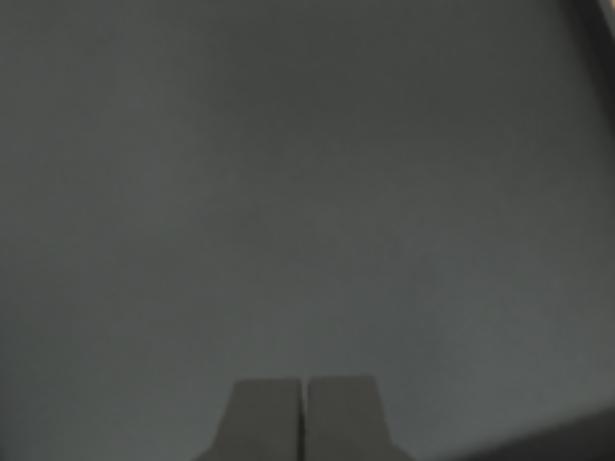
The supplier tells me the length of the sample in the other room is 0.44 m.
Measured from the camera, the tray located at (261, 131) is 0.254 m away.
